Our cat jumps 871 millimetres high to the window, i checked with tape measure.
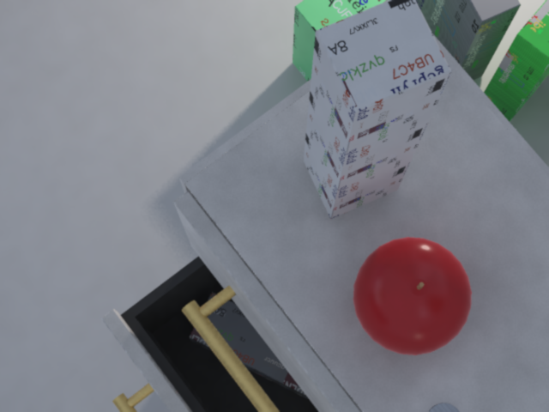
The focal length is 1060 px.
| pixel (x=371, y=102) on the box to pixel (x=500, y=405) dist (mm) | 254 |
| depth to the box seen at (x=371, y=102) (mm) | 445 |
